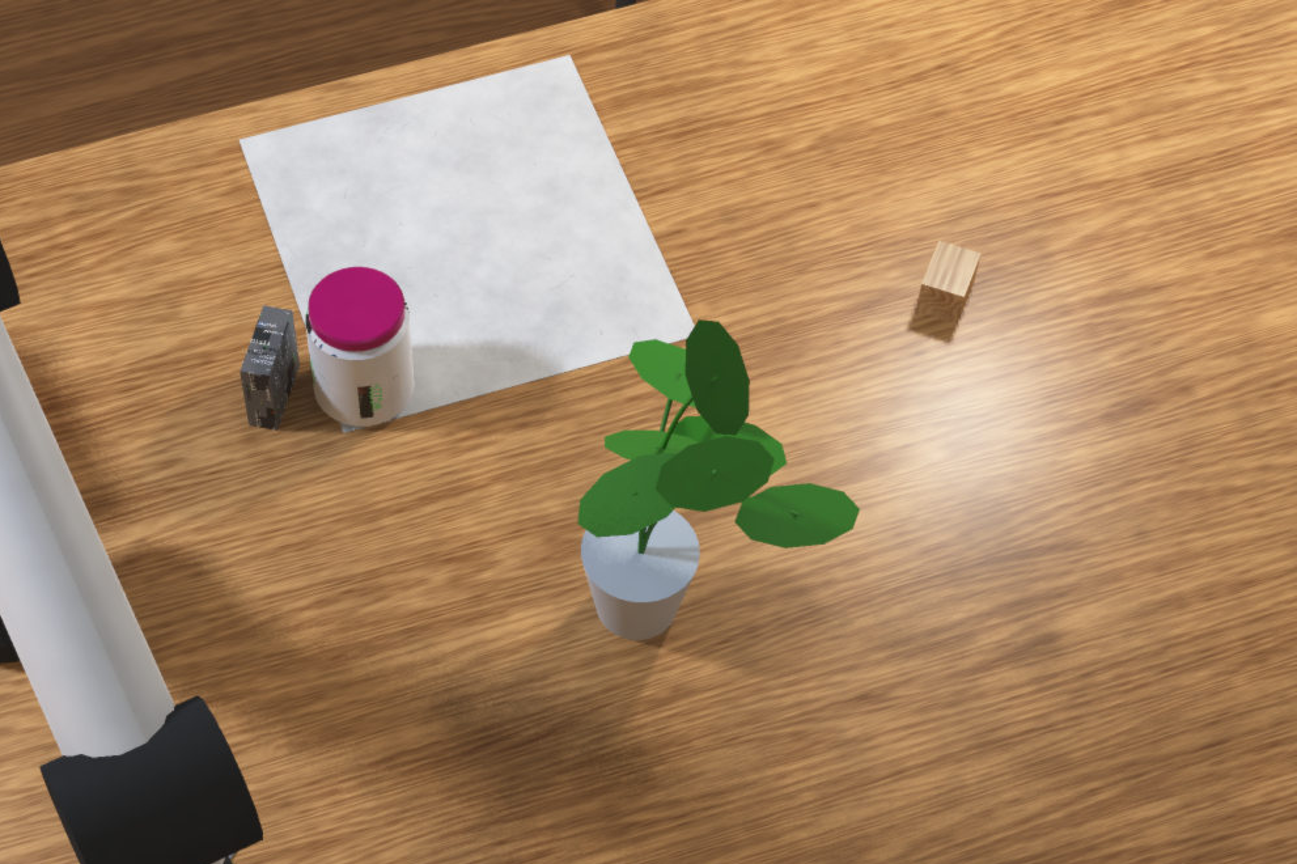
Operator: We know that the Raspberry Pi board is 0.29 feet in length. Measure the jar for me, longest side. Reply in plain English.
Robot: About 0.5 feet, I think.
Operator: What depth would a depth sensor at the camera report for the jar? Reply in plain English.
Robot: Maybe 6.8 feet.
